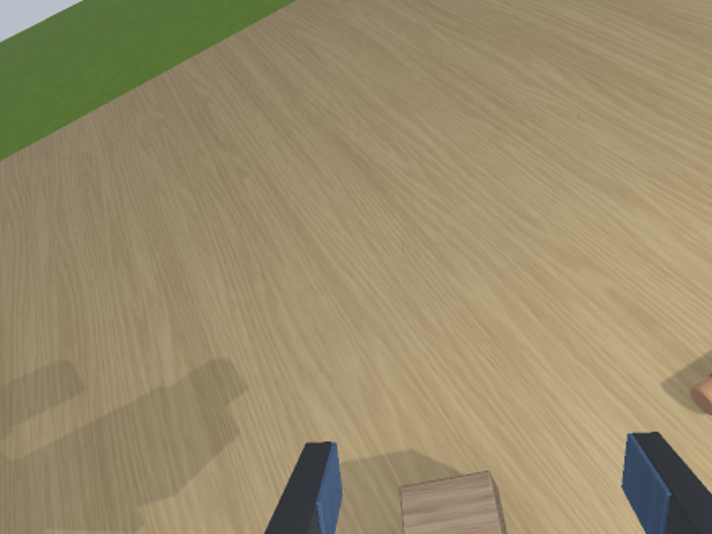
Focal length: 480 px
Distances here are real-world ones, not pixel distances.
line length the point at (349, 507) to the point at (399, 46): 470 millimetres.
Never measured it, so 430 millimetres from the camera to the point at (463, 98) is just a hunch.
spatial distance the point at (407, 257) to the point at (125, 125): 447 millimetres.
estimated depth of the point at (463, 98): 452 millimetres.
